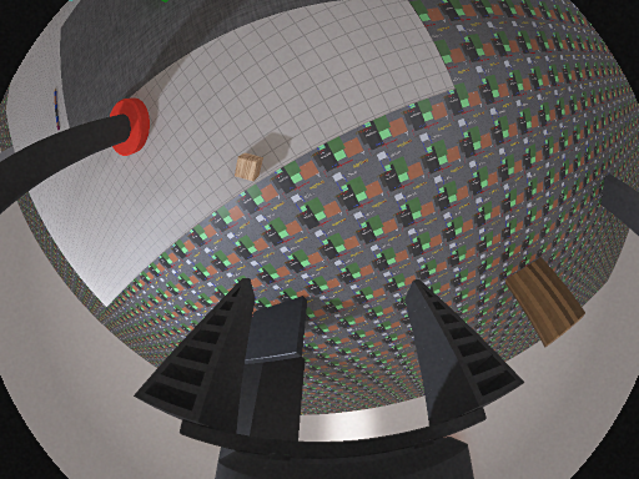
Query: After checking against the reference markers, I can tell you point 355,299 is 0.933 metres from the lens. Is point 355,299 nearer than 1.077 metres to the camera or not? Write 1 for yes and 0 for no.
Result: 1
